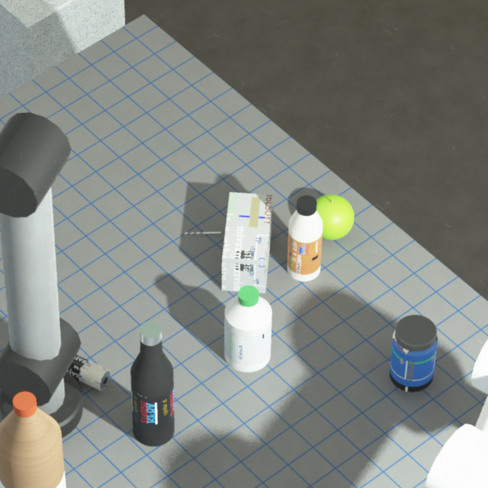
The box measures 0.07 m across.
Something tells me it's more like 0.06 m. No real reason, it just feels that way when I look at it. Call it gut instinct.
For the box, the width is 0.07 m.
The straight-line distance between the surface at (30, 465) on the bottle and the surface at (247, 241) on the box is 0.61 m.
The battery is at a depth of 3.42 m.
